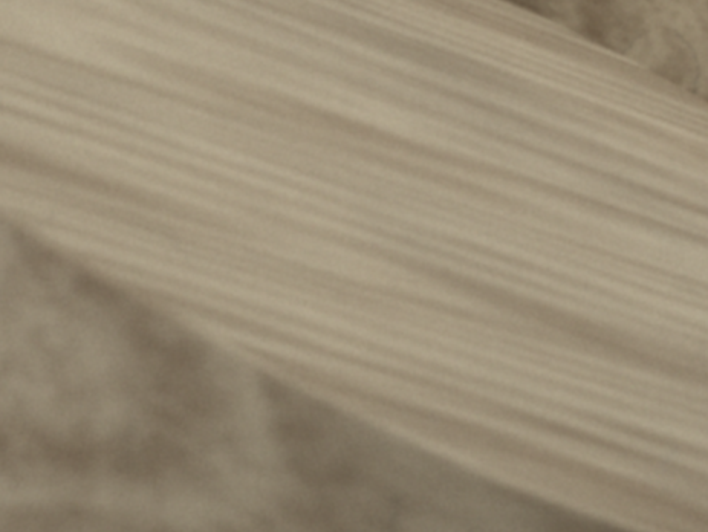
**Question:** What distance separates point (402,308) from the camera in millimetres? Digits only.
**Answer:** 403

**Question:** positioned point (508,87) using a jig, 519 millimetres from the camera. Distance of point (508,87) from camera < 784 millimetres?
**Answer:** yep

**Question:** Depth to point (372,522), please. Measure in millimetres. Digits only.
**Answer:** 293

